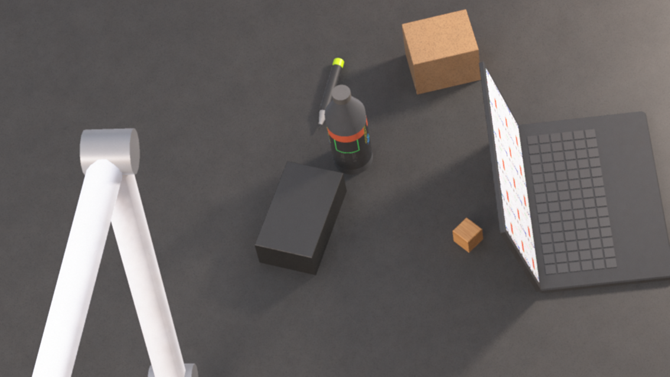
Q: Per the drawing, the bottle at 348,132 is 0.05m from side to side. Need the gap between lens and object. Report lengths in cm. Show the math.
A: Physical size = 5.0 cm, as given
Edges: (328, 133), (367, 126)
Apparent size = √((367 - 328)² + (133 - 126)²) = 40 px
Focal length ≈ 1960 px
Distance = focal length × physical size / apparent size = 1960 × 5.0 / 40 = 245.0 cm
